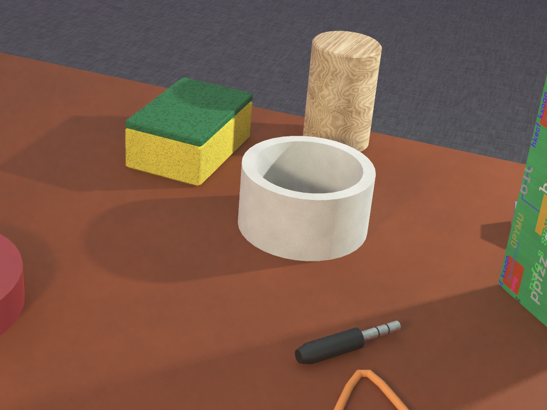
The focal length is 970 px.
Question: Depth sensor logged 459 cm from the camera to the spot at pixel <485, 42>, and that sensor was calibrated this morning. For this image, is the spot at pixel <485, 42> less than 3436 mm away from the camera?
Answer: No.

